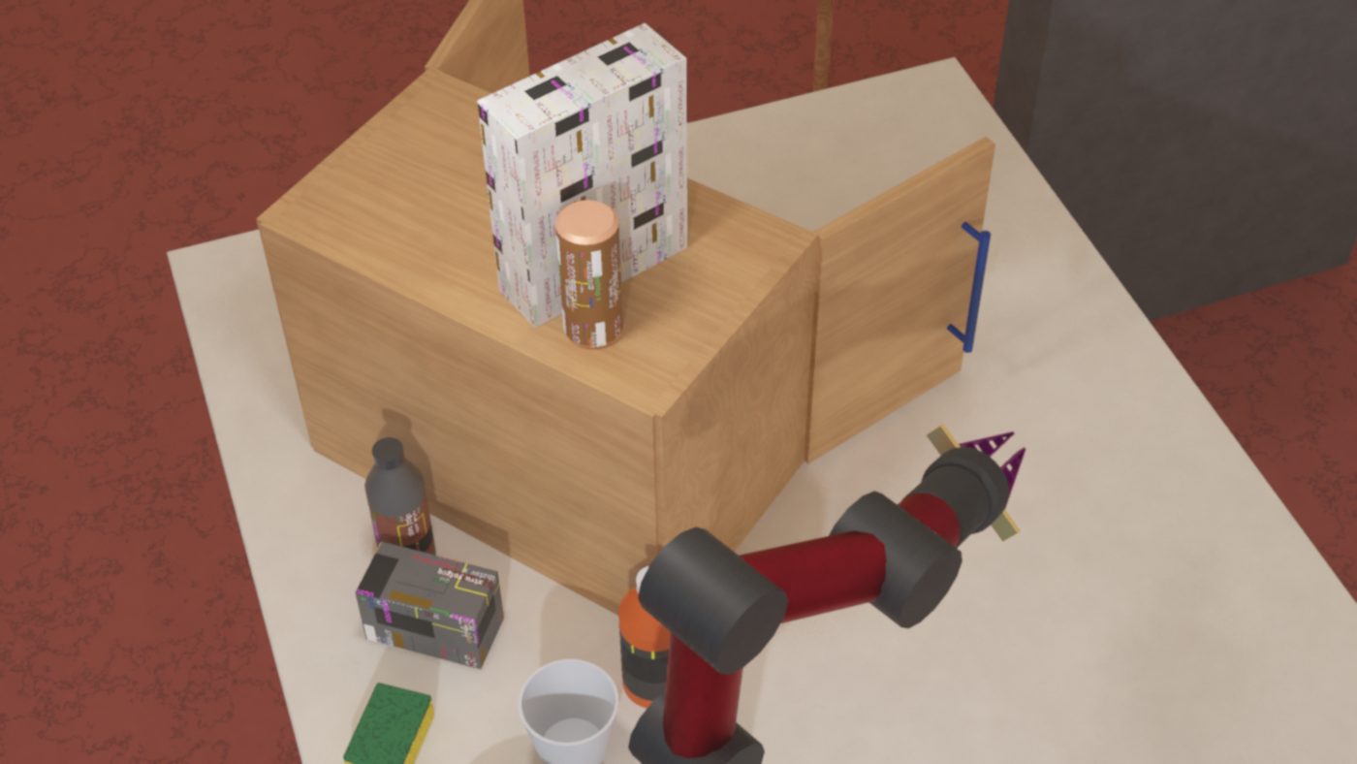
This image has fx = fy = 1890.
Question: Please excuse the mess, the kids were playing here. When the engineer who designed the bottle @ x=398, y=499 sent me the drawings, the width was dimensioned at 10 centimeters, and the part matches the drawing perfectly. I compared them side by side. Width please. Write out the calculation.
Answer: Real span = 10.0 cm (given)
So the width is 10.0 cm.
